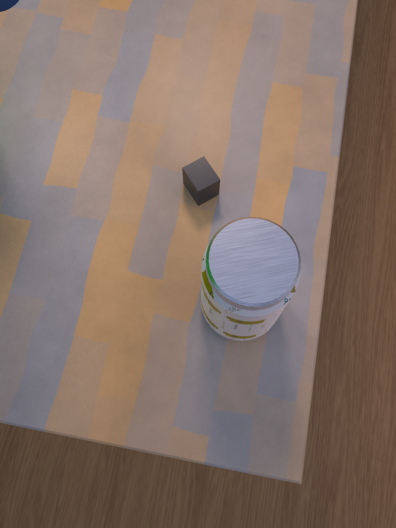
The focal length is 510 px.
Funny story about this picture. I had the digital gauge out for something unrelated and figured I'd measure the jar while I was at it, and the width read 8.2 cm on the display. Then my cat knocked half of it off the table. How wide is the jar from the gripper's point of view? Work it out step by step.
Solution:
Physical span = 8.2 cm (your figure)
So the width is 8.2 cm.
